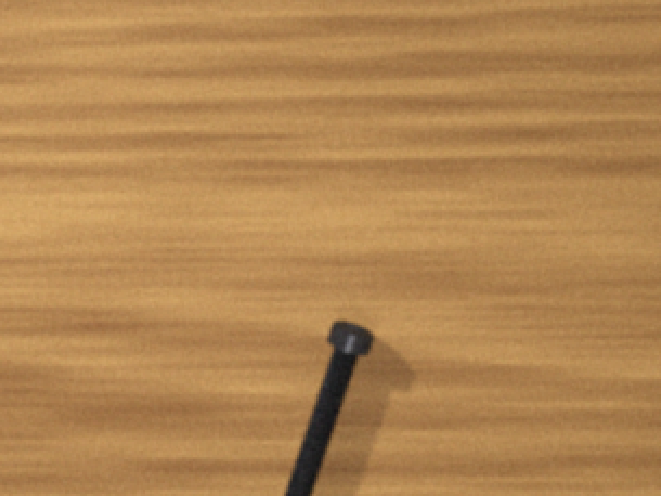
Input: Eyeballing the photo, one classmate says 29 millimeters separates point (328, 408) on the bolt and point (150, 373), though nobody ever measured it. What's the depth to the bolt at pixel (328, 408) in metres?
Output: 0.201 meters
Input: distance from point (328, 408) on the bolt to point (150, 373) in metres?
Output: 0.039 meters
